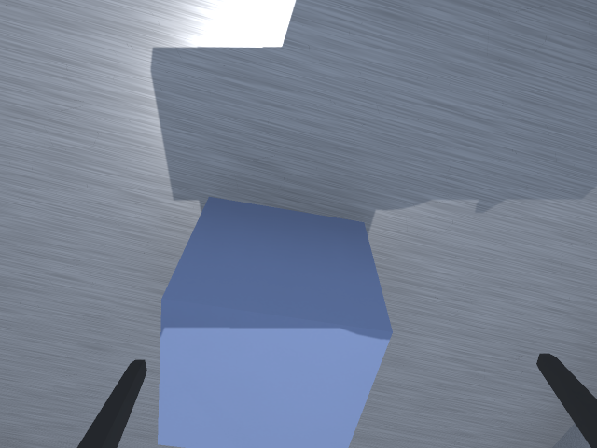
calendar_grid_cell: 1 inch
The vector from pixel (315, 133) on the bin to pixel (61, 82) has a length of 3.1 inches.
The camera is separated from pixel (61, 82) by 5 inches.
